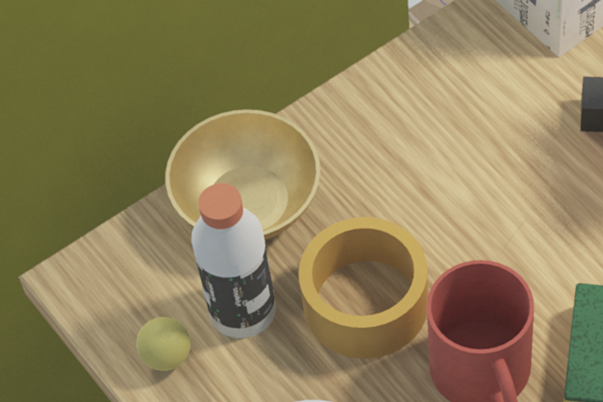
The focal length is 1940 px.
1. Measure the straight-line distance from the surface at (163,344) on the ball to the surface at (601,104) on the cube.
39 cm.
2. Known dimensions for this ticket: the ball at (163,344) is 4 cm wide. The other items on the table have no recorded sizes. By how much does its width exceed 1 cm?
3 cm.
